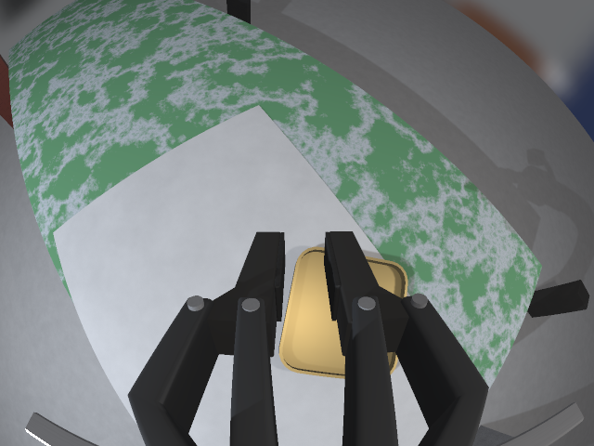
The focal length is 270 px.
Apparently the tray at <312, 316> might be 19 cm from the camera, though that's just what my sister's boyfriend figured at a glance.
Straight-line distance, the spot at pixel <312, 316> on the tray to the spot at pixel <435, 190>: 29.2 cm.
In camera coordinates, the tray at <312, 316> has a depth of 32.9 cm.
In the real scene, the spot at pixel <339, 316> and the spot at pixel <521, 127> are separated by 281.7 cm, point to point.
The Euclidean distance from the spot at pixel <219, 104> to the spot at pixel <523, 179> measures 219.8 cm.
